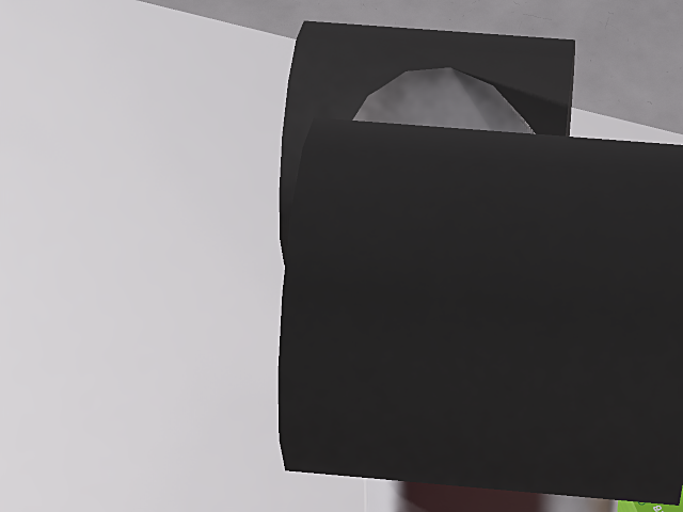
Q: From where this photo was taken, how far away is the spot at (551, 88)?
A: approximately 70.6 cm
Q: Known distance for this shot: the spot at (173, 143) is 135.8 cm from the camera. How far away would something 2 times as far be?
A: 271.6 cm
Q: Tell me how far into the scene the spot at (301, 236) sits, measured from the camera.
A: approximately 48.2 cm
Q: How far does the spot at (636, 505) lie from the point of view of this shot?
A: approximately 116.6 cm
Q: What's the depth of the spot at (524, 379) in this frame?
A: approximately 47.8 cm
